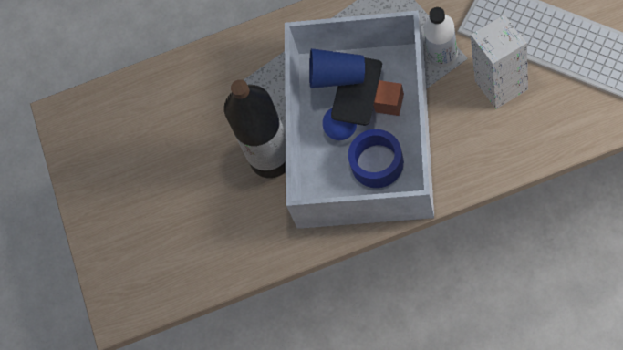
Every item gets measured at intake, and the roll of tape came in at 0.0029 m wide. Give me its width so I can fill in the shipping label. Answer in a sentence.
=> That 0.0029 m doesn't fit this picture. I'd estimate 0.1 m.
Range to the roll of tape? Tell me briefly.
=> 2.57 m from the camera.
